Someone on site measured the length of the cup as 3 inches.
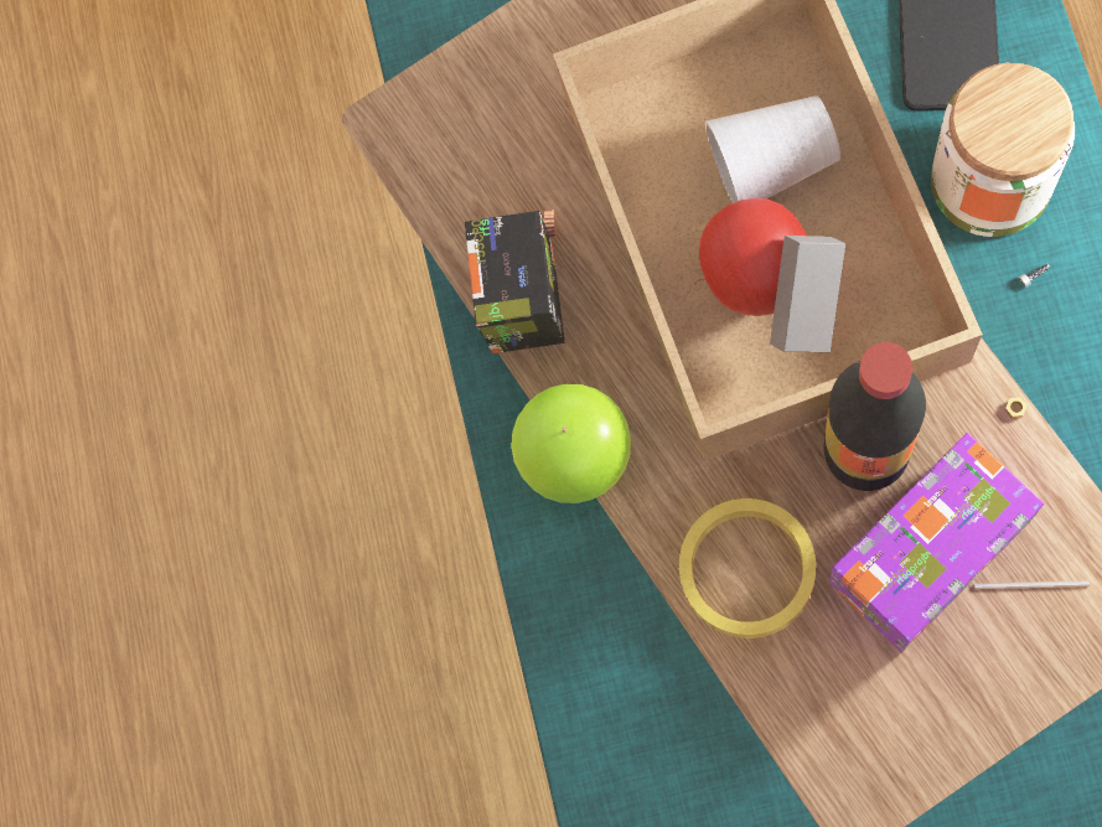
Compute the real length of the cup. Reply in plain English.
3 inches.
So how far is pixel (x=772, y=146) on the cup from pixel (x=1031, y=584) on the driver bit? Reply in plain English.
12 inches
